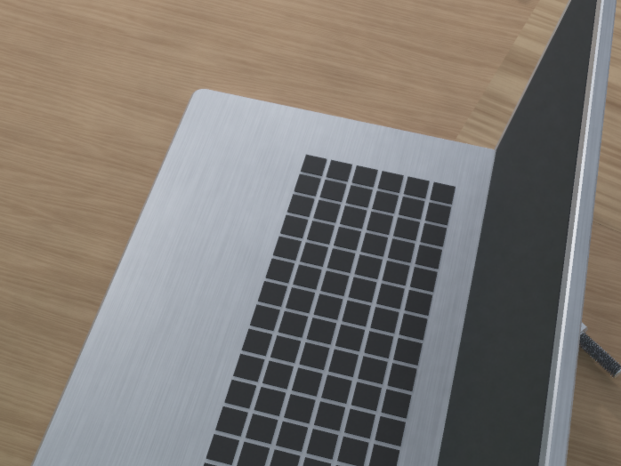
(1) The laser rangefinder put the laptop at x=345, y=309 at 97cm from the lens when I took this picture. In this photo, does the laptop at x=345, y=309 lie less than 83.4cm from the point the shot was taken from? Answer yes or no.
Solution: No
